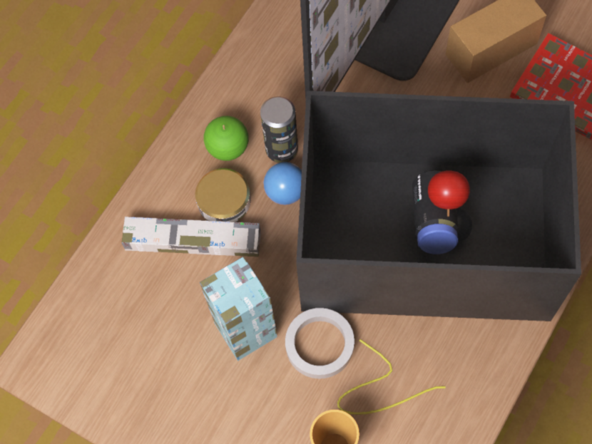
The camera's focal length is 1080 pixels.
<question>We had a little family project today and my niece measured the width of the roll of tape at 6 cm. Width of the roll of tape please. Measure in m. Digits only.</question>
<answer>0.06</answer>
